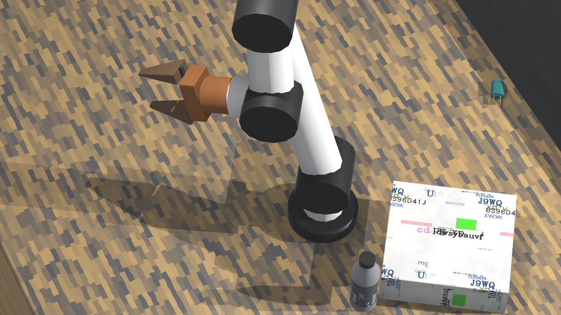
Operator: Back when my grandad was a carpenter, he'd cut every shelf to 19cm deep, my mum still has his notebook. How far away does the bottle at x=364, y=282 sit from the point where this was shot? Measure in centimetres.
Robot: About 366cm
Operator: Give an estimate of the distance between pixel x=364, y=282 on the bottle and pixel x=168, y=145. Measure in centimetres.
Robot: About 53cm
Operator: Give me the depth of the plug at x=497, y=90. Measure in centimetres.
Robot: About 403cm
